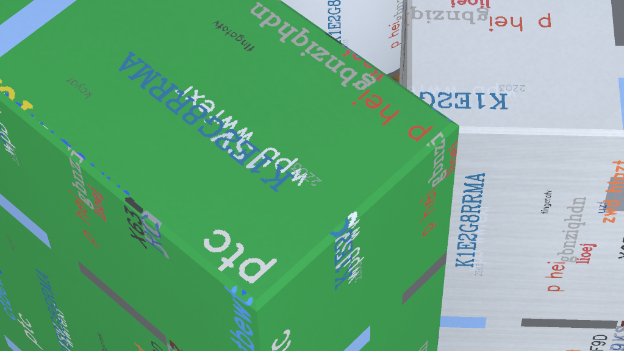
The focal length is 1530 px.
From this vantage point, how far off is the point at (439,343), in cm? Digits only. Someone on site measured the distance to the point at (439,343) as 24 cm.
24

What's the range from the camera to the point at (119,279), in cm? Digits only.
16.7

